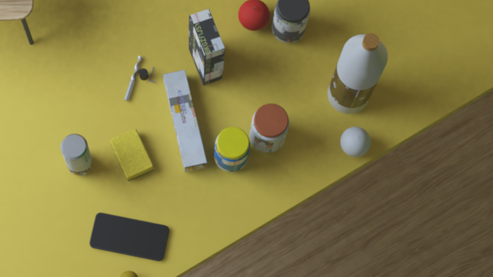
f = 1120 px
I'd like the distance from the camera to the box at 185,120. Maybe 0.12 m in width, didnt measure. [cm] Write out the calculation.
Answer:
Real span: about 4.9 cm
Opposite edges: (173, 123), (196, 118)
Apparent span = sqrt((196 - 173)^2 + (123 - 118)^2) = 24 px
Distance from the camera = focal length * real span / apparent span = 1120 * 4.9 / 24 = 228.7 cm
